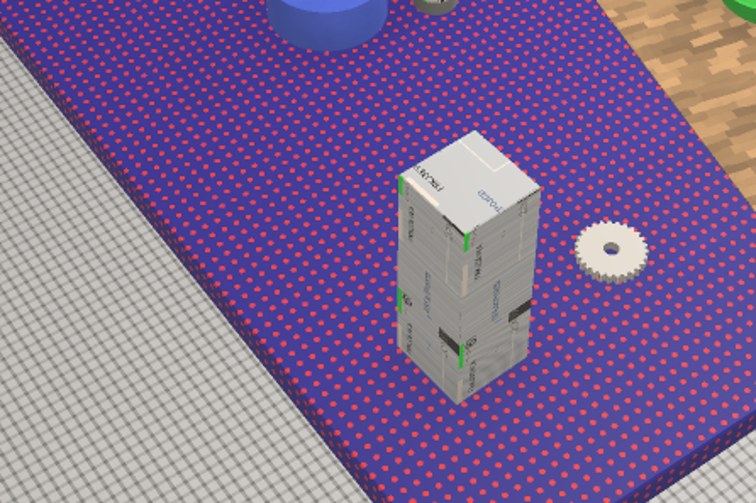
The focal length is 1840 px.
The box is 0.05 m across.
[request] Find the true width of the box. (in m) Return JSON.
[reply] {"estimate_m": 0.05}
